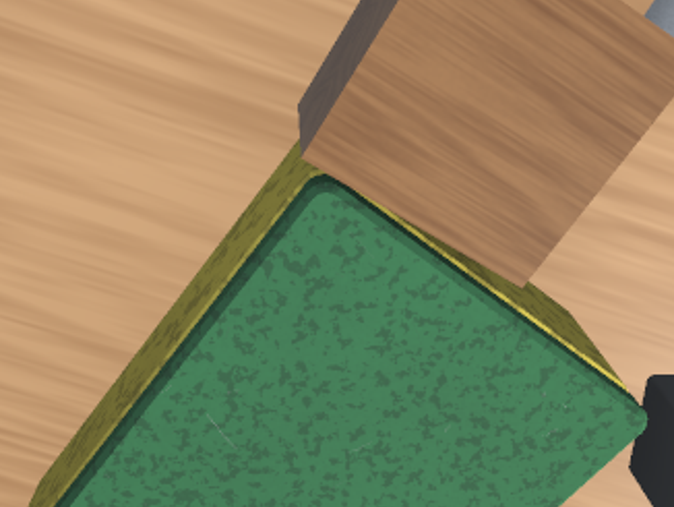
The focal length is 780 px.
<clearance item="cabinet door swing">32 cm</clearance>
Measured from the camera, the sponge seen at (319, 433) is 11 cm away.
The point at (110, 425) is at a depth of 12 cm.
